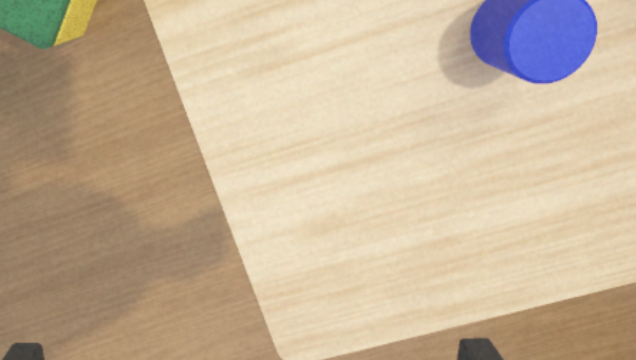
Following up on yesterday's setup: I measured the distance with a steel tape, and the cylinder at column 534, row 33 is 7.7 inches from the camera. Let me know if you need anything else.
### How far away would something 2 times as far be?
15.4 inches

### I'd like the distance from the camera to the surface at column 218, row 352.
10.8 inches

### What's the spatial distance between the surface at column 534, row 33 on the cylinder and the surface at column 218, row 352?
7.5 inches

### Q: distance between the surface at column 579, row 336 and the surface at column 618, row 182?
3 inches

